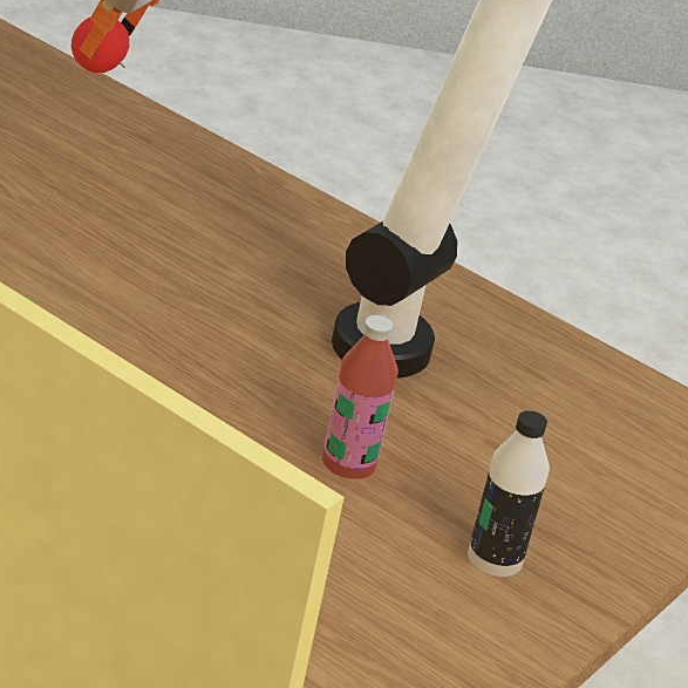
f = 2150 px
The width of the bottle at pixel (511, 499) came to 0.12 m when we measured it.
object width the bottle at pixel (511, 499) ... 0.12 m
